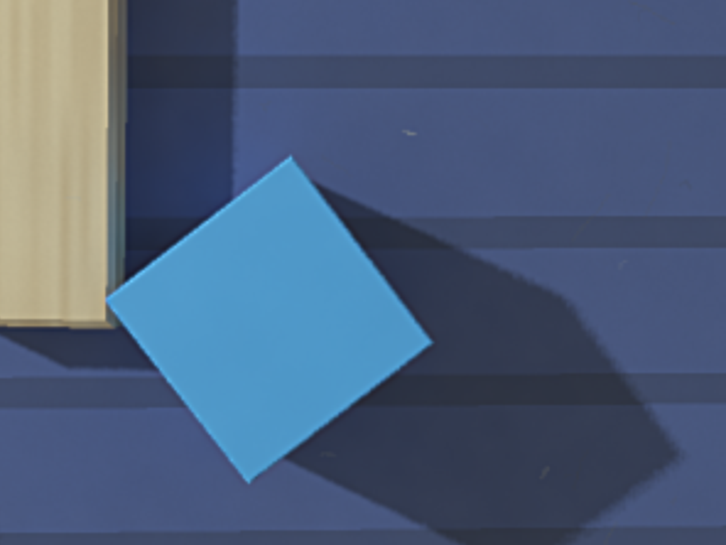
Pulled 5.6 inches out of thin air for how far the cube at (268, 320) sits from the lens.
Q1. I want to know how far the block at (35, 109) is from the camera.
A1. 8.1 inches.

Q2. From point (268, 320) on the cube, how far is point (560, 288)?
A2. 2.7 inches.

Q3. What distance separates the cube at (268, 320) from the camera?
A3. 7.4 inches.

